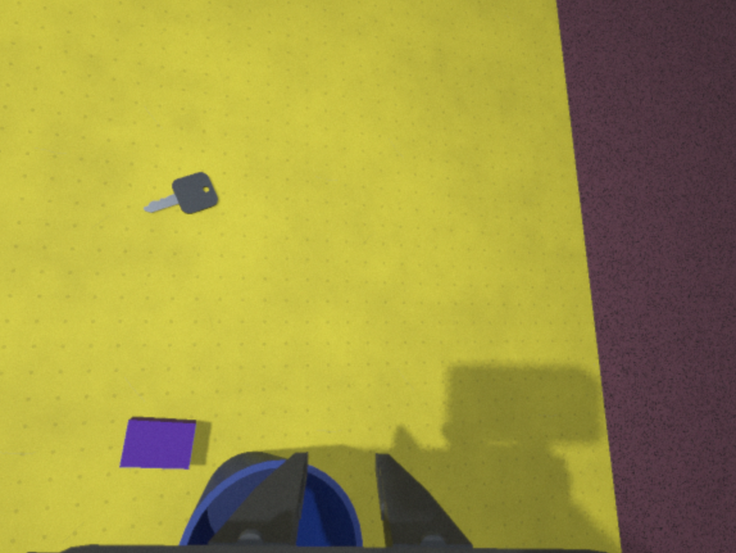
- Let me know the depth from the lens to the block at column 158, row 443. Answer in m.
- Maybe 0.252 m.
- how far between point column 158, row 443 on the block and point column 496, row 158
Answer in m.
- approx 0.319 m
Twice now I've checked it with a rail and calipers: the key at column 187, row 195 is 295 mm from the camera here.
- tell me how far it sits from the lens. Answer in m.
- According to the information above, 0.295 m.
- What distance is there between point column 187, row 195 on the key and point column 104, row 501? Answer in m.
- 0.181 m
